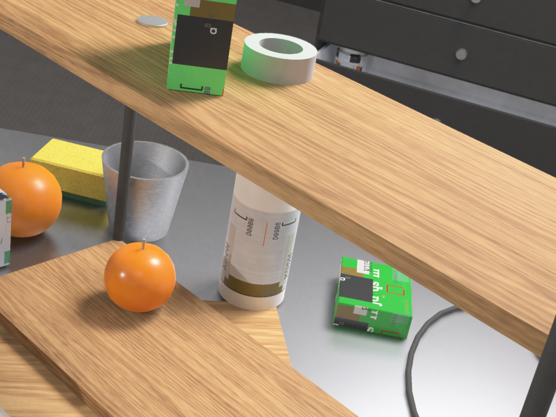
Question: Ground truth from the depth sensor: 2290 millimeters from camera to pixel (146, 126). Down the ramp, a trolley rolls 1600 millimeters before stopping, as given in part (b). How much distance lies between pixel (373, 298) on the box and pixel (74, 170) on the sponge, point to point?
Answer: The direct distance between pixel (373, 298) on the box and pixel (74, 170) on the sponge works out to 280 millimeters.

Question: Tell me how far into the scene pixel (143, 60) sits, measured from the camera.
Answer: Relative to the camera, pixel (143, 60) sits at a depth of 536 millimeters.

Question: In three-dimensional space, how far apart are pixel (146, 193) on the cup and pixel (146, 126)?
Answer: The vector from pixel (146, 193) on the cup to pixel (146, 126) has a length of 1552 millimeters.

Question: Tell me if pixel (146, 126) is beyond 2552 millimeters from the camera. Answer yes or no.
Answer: No.

